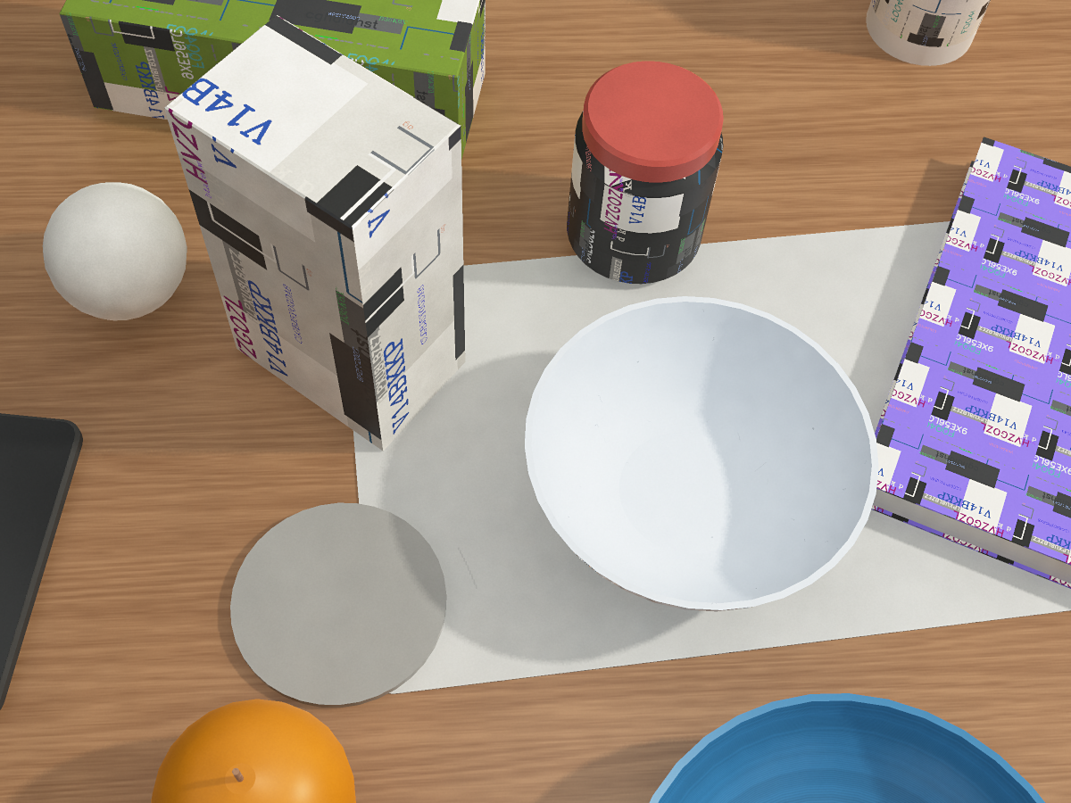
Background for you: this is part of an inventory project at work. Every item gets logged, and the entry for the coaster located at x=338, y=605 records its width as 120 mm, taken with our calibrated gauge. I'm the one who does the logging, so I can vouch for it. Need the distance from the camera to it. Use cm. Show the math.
True span: about 12.0 cm (given)
Endpoints: (230, 605), (445, 605)
Span in pixels = 445 - 230 = 215 px
Focal length: about 1310 px
Depth = focal length * true span / span in pixels = 1310 * 12.0 / 215 = 73.1 cm
